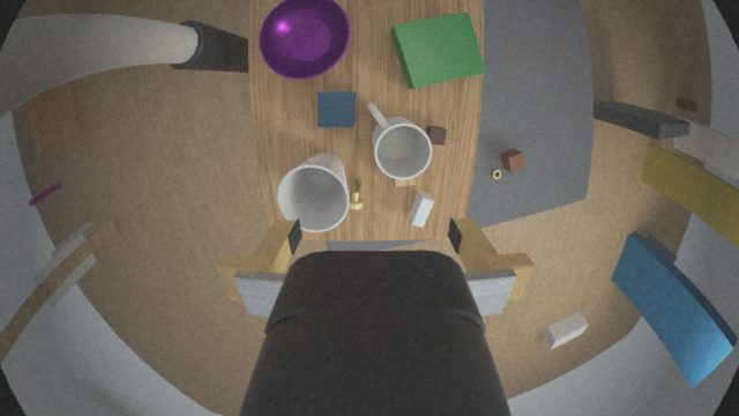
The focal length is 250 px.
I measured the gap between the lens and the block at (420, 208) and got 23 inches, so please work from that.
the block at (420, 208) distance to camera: 23 inches
